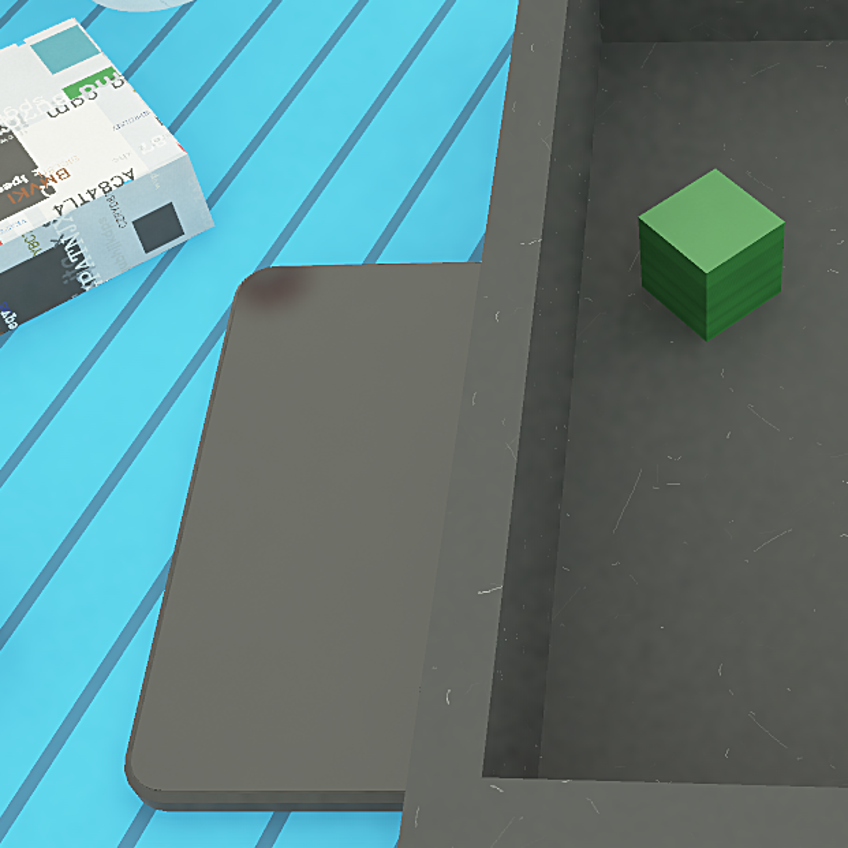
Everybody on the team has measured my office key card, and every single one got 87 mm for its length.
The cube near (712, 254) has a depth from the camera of 370 mm.
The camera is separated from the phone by 349 mm.
